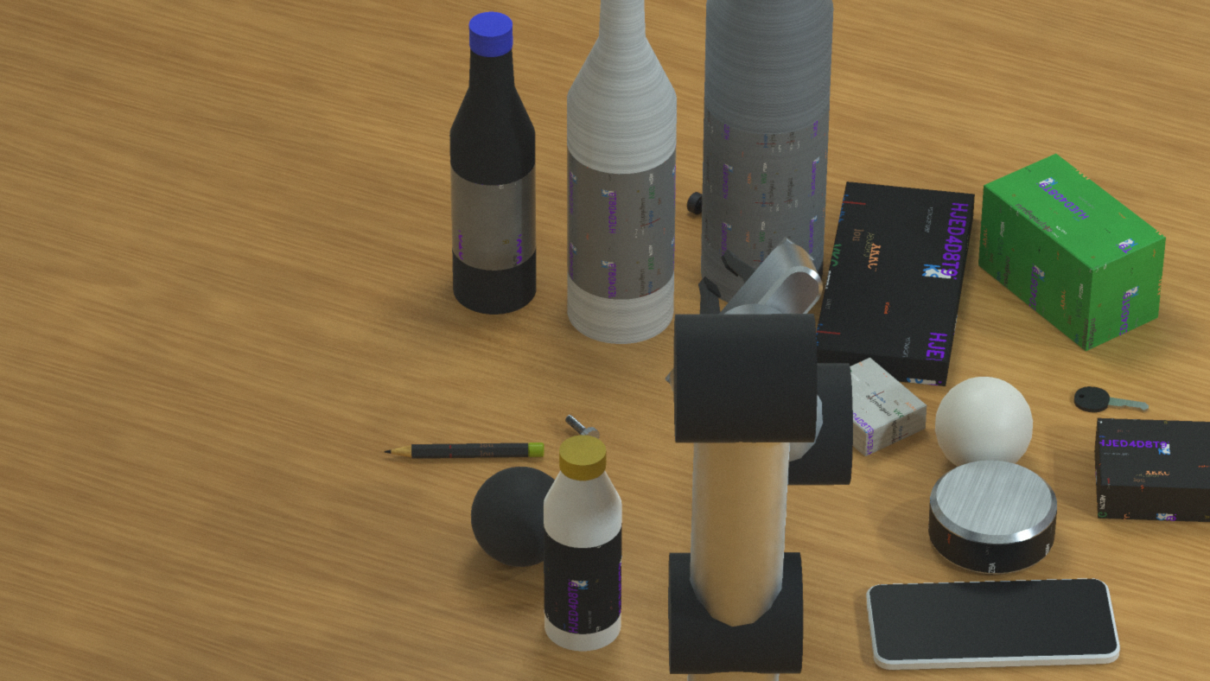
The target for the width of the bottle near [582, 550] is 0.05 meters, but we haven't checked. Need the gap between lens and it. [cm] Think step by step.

Real size: about 5.0 cm
Opposite edges: (544, 543), (620, 543)
Size in the image = 620 - 544 = 76 px
Focal length: about 4660 px
Distance = focal length * real size / size in the image = 4660 * 5.0 / 76 = 306.6 cm
